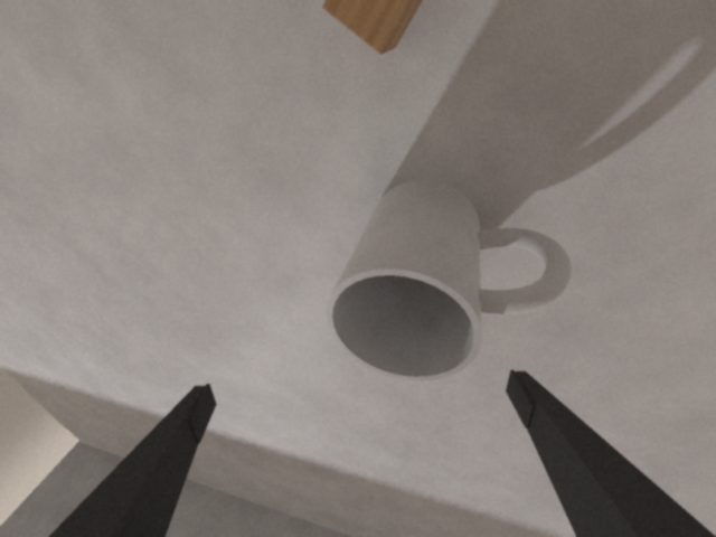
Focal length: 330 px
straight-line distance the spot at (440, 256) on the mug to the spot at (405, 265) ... 1.7cm
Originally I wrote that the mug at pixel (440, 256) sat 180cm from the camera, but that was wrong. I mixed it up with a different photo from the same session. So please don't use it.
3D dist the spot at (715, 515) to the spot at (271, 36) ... 51.1cm
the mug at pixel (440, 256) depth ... 13.2cm
